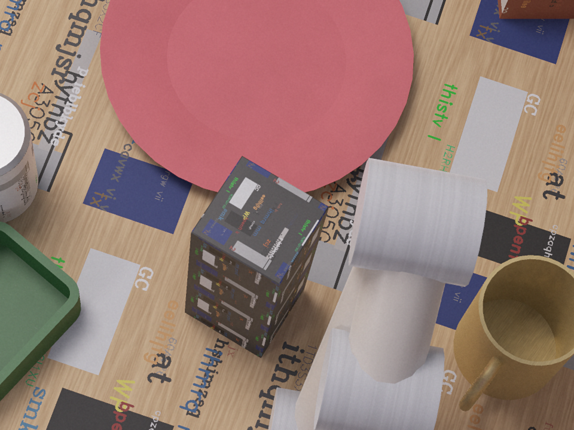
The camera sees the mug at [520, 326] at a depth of 1371 mm.
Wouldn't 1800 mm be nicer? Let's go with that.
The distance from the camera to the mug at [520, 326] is 1371 mm.
